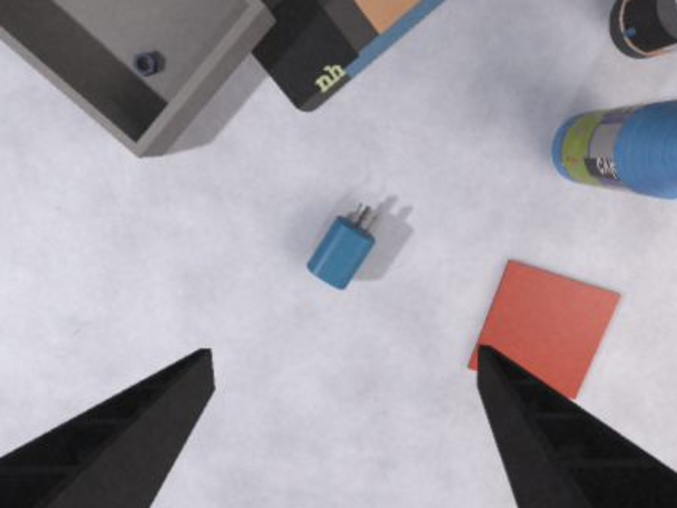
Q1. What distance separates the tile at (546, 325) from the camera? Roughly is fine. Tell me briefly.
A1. About 36 centimeters from the camera.

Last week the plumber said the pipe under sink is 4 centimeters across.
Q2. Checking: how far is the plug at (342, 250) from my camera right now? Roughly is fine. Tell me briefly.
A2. 33 centimeters, roughly.

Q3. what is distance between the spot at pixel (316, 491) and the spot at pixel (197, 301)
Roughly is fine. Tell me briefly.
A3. Somewhere around 18 centimeters.

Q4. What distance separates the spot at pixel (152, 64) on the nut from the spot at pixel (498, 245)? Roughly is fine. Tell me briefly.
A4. ~27 centimeters

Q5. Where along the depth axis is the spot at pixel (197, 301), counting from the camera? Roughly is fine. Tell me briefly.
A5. Roughly 38 centimeters from the viewpoint.

